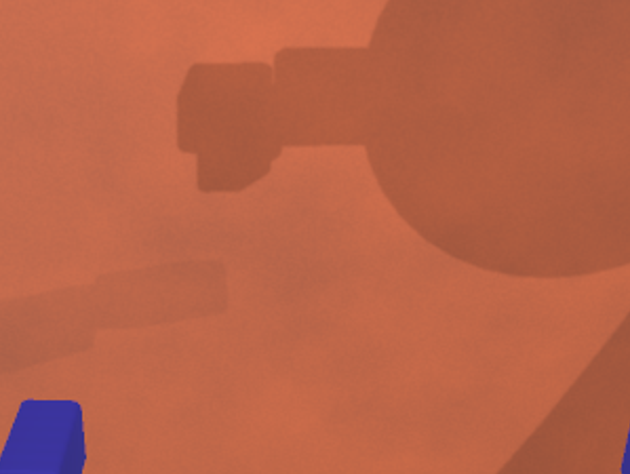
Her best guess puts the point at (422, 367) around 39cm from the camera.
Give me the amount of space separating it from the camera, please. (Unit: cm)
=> 23.3cm
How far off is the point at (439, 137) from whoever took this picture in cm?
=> 20.4cm
